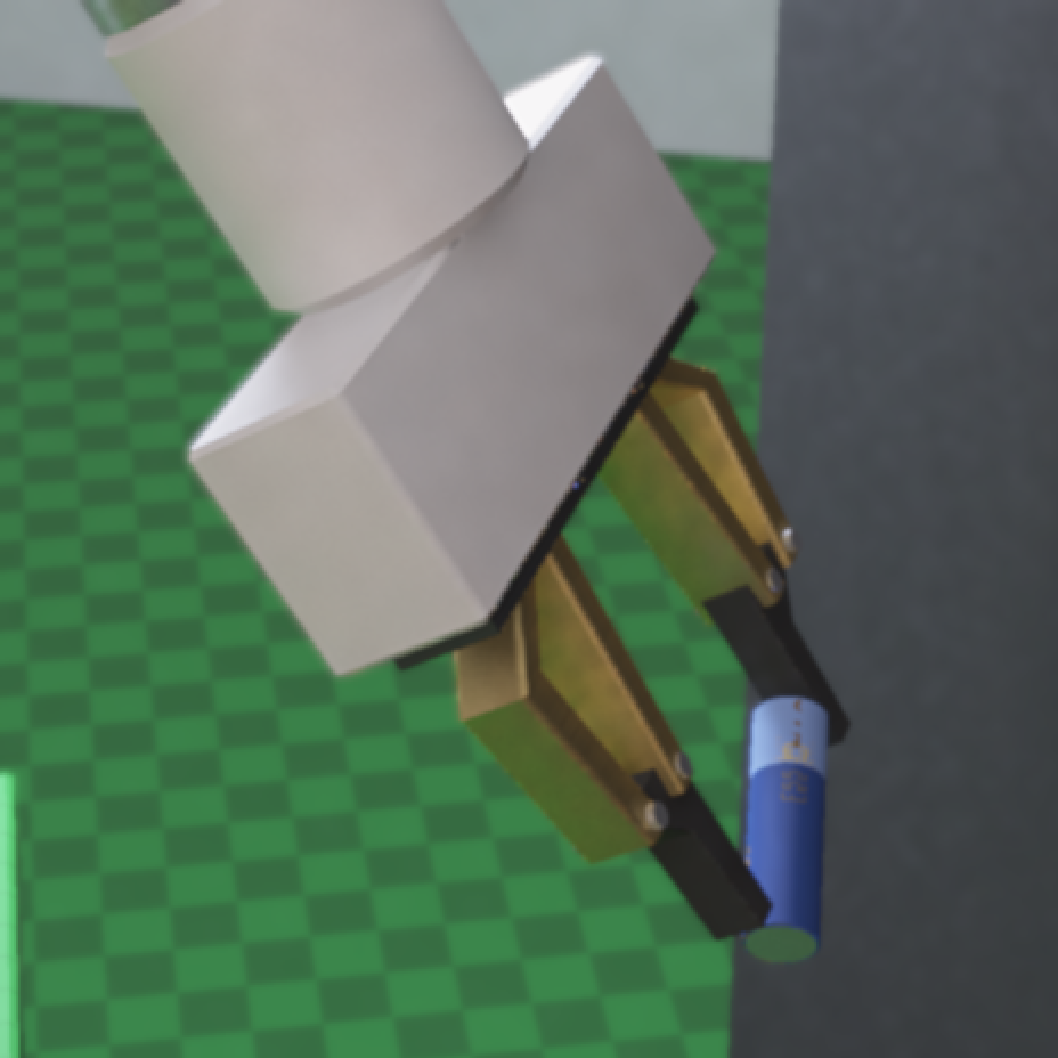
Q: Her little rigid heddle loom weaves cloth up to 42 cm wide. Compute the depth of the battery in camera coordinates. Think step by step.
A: True size ≈ 1.4 cm
Endpoints: (749, 828), (825, 832)
Size in the image = √((825 − 749)² + (832 − 828)²) = 76 px
Focal length ≈ 3090 px
Depth = focal length × true size / size in the image = 3090 × 1.4 / 76 = 56.9 cm
